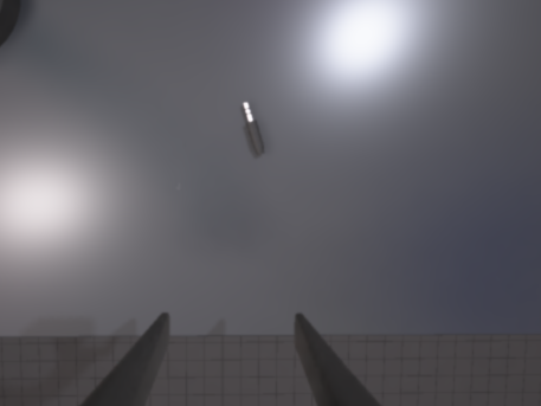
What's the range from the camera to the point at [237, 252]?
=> roughly 247 mm
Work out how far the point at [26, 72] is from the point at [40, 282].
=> roughly 151 mm
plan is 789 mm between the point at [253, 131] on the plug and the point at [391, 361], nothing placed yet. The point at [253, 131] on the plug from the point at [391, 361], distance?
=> roughly 1108 mm
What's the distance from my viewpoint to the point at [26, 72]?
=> roughly 215 mm
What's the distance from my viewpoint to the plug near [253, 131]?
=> roughly 232 mm
